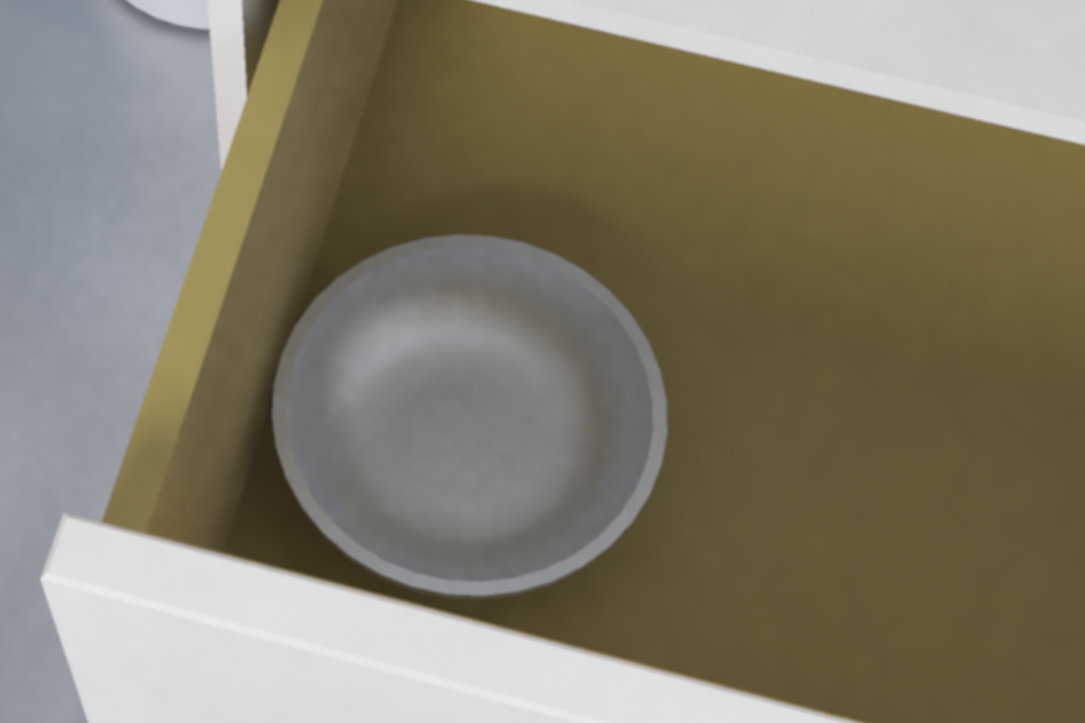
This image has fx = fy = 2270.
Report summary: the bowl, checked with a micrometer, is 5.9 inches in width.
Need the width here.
5.9 inches.
